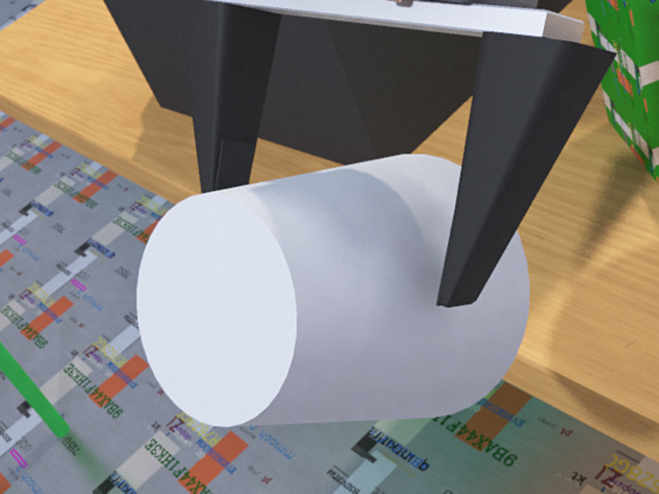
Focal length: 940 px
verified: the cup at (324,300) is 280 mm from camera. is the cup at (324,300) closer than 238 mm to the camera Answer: no
